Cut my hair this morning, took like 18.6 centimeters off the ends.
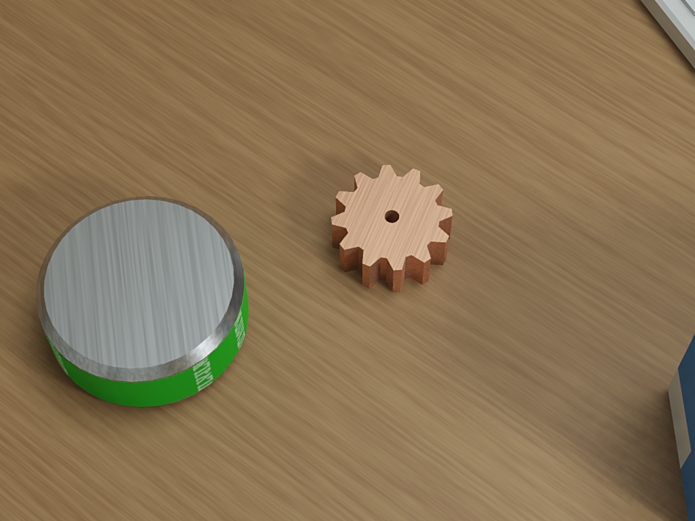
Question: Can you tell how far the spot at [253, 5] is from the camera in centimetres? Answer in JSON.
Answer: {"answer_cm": 68.9}

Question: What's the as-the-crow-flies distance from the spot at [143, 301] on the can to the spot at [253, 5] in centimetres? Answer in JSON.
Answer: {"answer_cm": 18.4}

